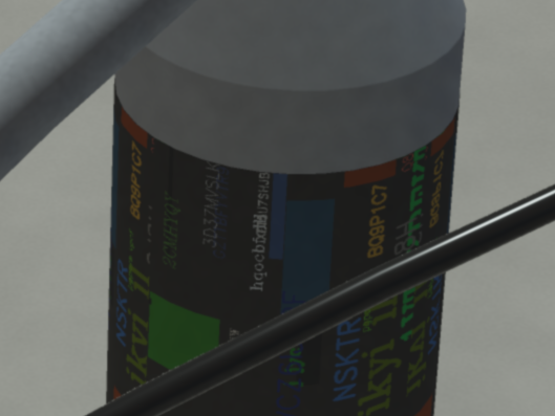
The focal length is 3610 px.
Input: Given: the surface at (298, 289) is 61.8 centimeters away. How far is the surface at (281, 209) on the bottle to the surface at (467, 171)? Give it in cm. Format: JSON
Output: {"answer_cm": 19.5}
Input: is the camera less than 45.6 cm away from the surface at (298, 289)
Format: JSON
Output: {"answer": false}
